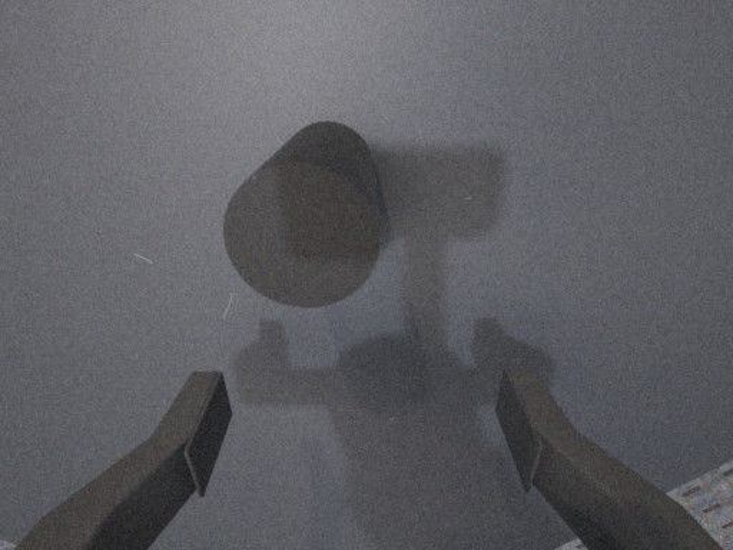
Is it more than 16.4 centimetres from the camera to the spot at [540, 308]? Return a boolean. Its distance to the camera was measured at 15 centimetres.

False

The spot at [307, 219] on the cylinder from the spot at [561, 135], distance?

9.2 centimetres.

